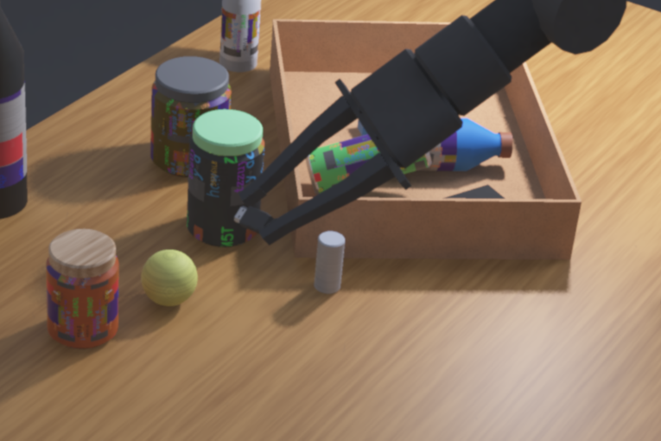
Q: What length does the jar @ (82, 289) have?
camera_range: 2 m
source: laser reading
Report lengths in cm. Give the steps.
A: Distance ≈ 200.0 cm (given)
Opposite edges: (82, 229), (82, 348)
Size in pixels = 348 - 229 = 119 px
Focal length ≈ 1650 px
Real size = distance × size in pixels / focal length = 200.0 × 119 / 1650 = 14.4 cm
